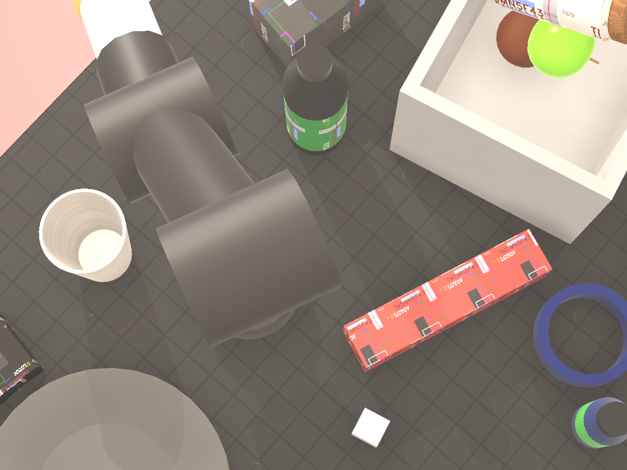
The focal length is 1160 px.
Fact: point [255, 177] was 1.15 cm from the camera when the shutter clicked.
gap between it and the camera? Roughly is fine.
About 1.15m, going by the photo. Is 1.15 cm a typo?
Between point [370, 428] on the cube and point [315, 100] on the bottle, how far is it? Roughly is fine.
0.3m
